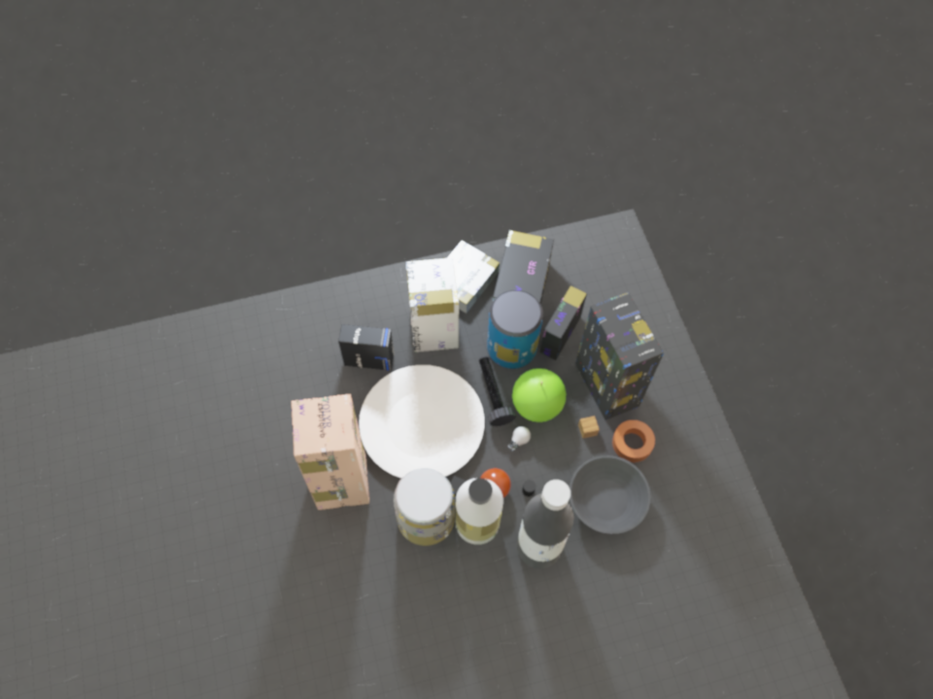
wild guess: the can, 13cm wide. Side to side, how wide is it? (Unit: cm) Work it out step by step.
Depth ≈ 125.5 cm
Endpoints: (489, 326), (540, 332)
Size in the image = √((540 − 489)² + (332 − 326)²) = 51 px
Focal length ≈ 910 px
Real size = depth × size in the image ÷ focal length = 125.5 × 51 ÷ 910 = 7.0 cm
